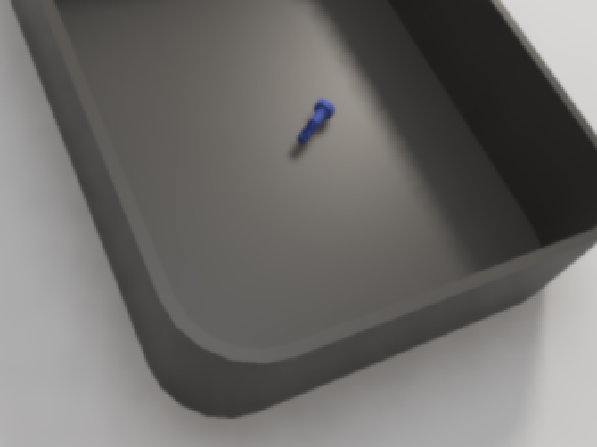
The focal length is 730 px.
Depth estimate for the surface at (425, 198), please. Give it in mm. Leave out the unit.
386
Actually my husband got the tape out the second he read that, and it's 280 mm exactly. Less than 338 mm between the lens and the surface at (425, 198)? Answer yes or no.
yes
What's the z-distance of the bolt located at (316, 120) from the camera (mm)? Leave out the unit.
279
